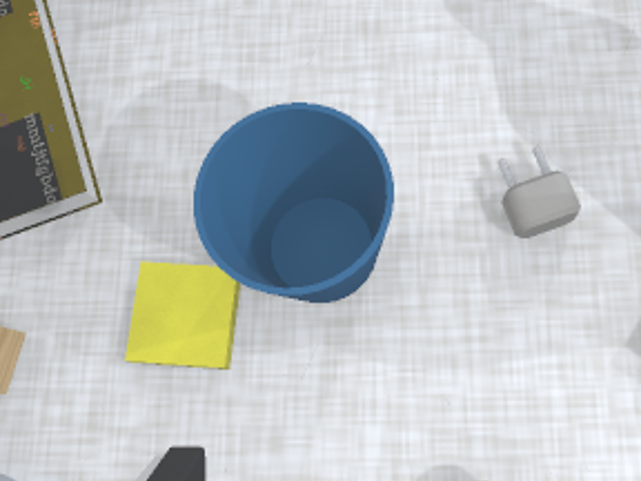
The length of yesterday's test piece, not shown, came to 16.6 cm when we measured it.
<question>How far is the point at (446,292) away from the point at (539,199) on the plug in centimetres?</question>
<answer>The distance from the point at (539,199) on the plug to the point at (446,292) is 6.6 cm.</answer>
